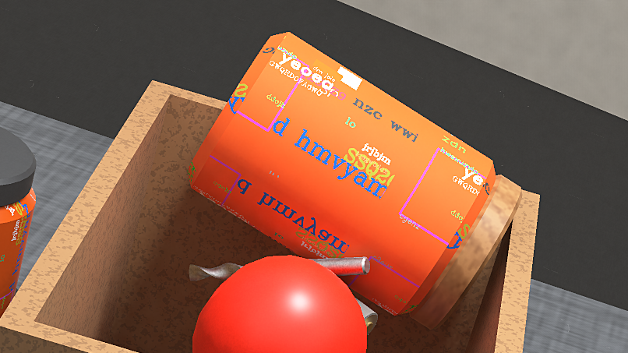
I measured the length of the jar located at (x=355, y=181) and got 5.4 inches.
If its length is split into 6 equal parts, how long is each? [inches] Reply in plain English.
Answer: Going by the figure you gave, it's 0.9 inches.
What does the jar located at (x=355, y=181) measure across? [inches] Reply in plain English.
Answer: 3.3 inches wide.
